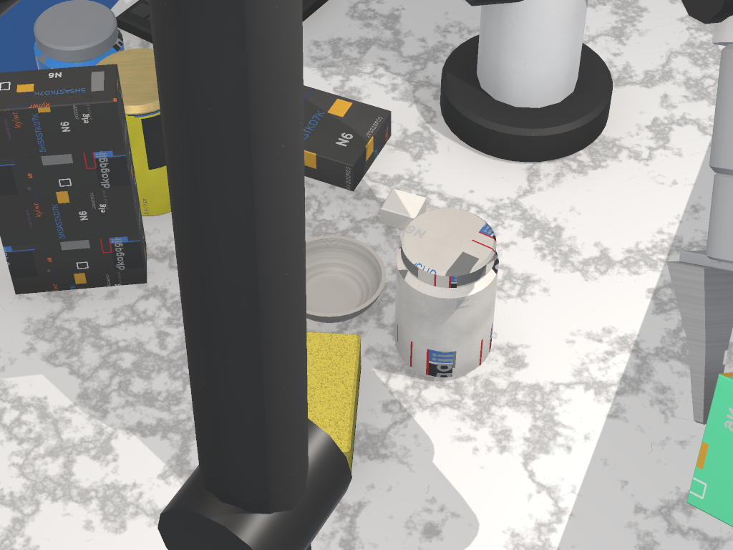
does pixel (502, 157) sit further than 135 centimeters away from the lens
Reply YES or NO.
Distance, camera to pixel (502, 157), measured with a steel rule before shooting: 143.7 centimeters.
YES
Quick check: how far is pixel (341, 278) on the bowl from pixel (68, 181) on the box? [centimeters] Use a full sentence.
A straight line from pixel (341, 278) on the bowl to pixel (68, 181) on the box would be 26.3 centimeters long.
